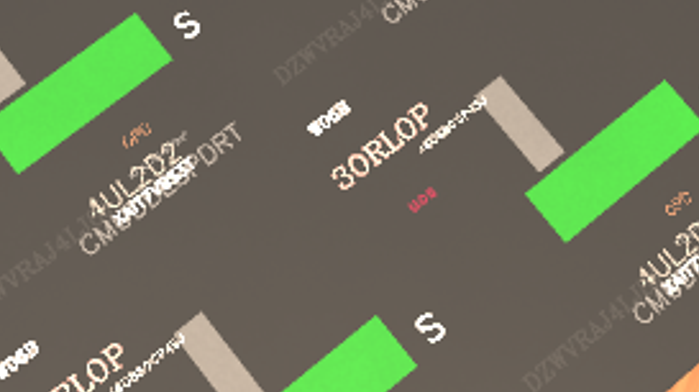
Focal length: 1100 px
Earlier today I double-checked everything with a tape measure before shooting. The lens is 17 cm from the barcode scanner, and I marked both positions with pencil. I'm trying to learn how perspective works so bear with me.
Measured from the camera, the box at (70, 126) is 15.6 cm away.
